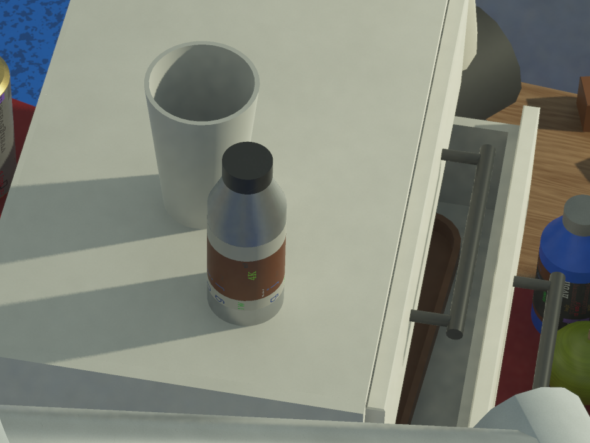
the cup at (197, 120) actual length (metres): 0.12
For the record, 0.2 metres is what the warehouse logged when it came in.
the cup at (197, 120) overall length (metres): 0.2
